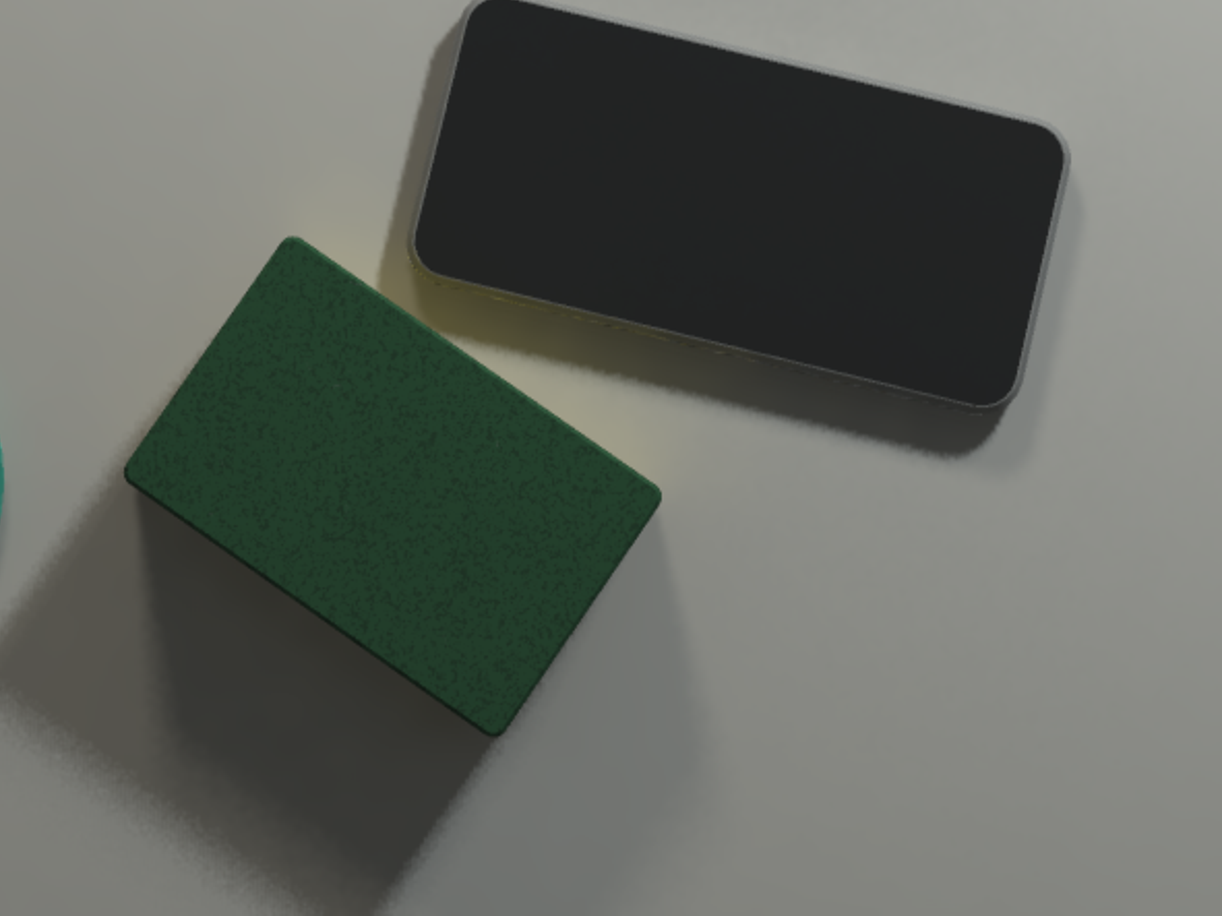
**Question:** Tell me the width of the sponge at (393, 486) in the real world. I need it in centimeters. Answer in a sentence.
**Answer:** The sponge at (393, 486) measures 7 cm across.

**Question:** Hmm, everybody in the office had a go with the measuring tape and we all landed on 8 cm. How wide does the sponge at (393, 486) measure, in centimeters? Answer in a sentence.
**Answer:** The true width of the sponge at (393, 486) is 8 cm.

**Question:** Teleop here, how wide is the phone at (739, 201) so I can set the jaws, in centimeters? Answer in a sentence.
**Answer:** Edge to edge, the phone at (739, 201) spans 8 cm.

